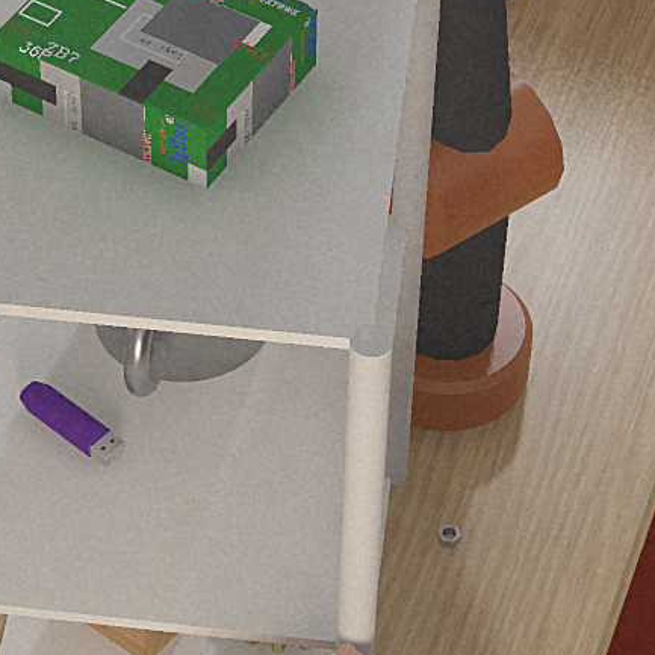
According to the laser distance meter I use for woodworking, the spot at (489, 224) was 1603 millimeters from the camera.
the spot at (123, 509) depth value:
1388 millimeters
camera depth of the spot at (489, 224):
1603 millimeters
